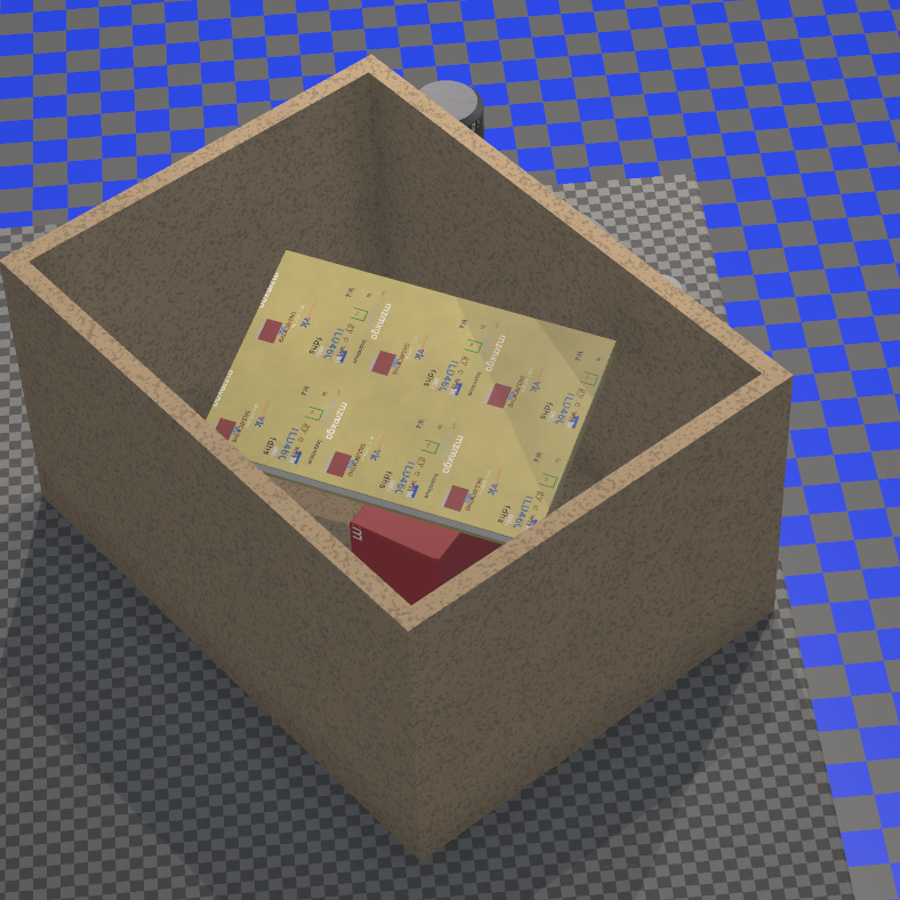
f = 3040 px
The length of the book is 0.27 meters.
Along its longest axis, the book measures 0.27 meters.
